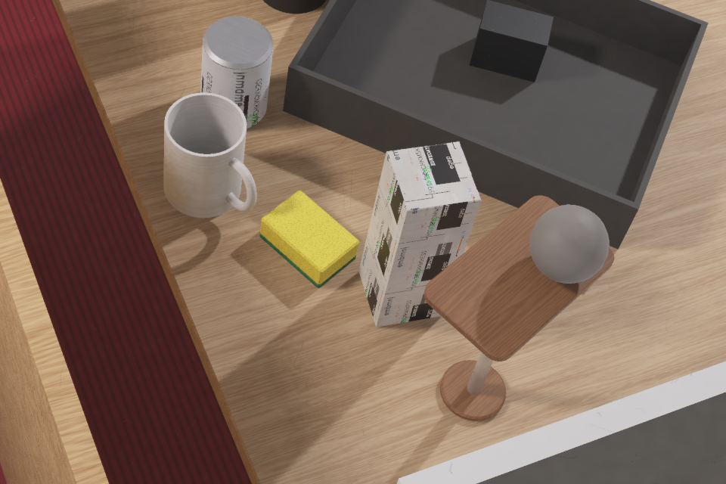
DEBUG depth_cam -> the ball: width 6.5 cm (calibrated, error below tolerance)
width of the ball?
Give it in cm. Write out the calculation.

Actual span ~ 6.5 cm (your figure)
So the width is 6.5 cm.
